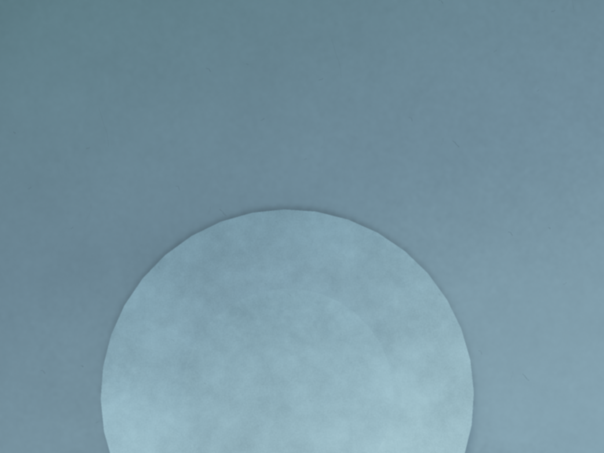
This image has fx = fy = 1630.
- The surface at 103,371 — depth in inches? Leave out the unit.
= 39.5
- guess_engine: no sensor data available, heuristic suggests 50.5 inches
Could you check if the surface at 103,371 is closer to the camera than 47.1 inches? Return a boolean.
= true
